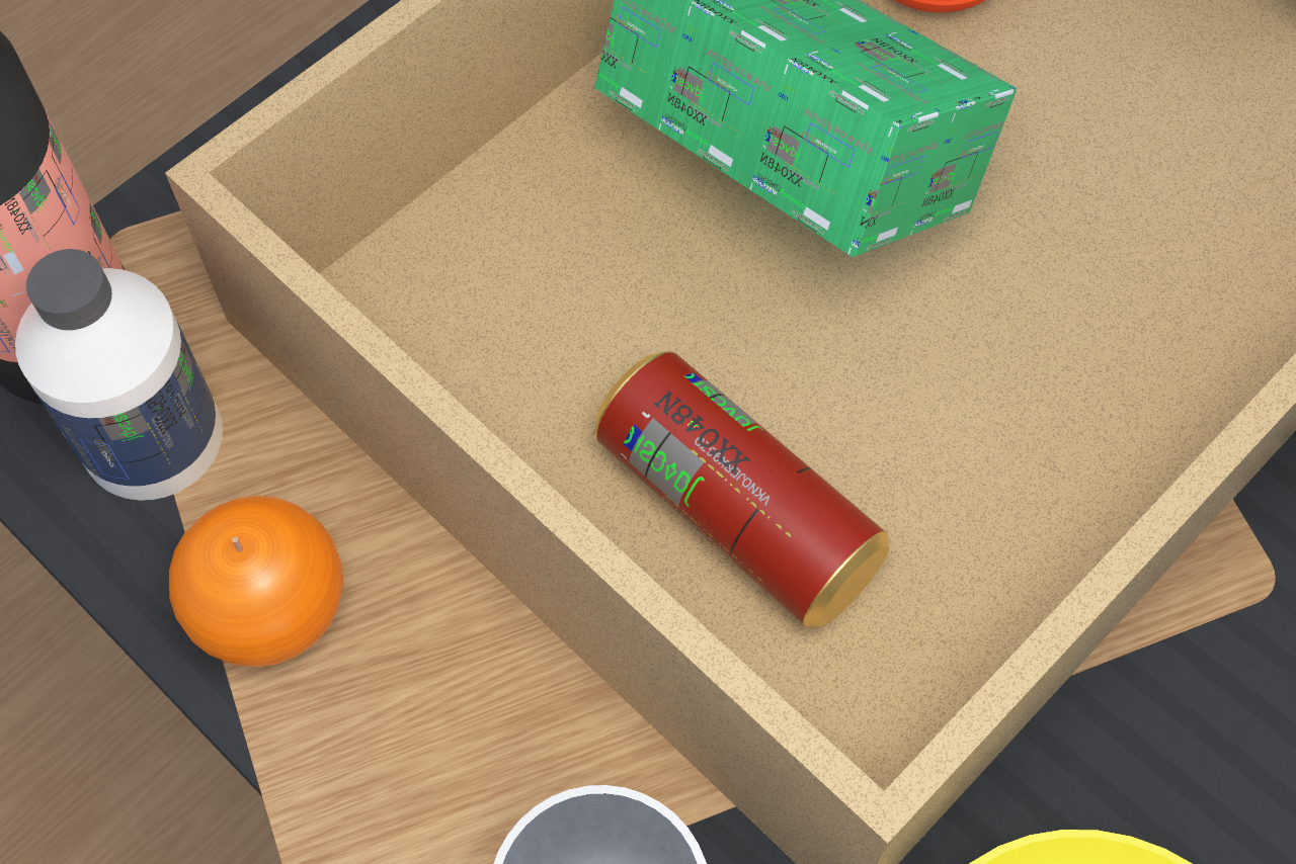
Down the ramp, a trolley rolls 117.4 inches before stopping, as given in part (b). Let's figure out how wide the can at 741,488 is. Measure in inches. approx. 2 inches
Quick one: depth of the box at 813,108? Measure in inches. approx. 28.1 inches
